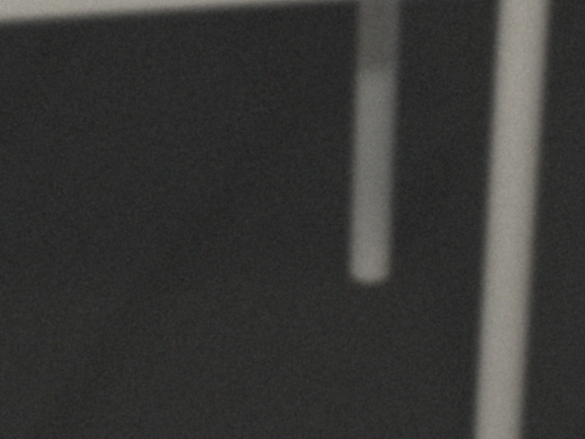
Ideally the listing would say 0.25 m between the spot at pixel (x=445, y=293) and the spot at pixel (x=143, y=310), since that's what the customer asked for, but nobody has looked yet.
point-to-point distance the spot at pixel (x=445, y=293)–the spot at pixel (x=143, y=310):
0.23 m
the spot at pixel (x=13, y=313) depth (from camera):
2.38 m
